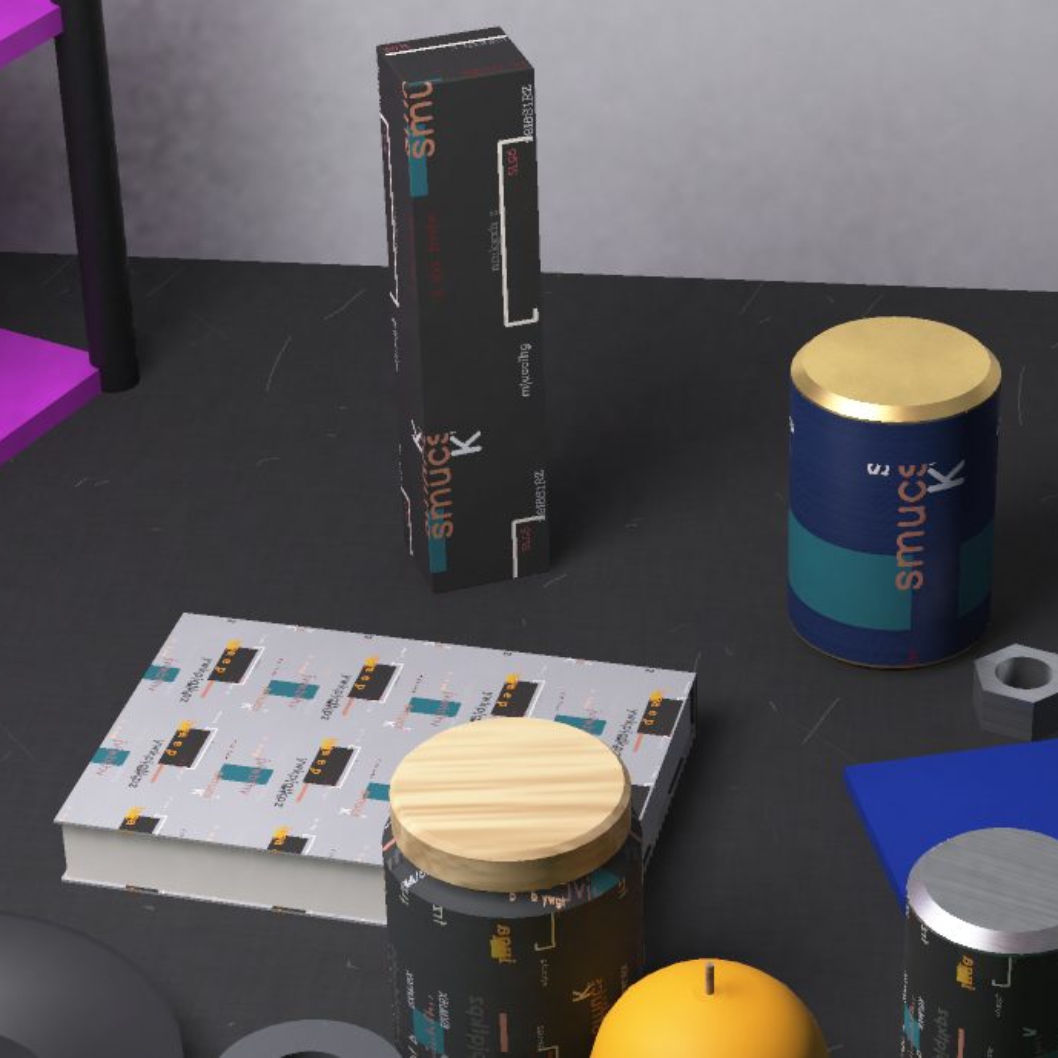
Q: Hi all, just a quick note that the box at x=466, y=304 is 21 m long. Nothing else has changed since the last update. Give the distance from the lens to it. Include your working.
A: 21 m can't be right, so I'll go by the picture.
Actual size ≈ 21.3 cm
Edge pixels: (453, 33), (484, 582)
Size in the image = √((484 - 453)² + (582 - 33)²) = 550 px
Focal length ≈ 3340 px
Depth = focal length × actual size / size in the image = 3340 × 21.3 / 550 = 129.3 cm
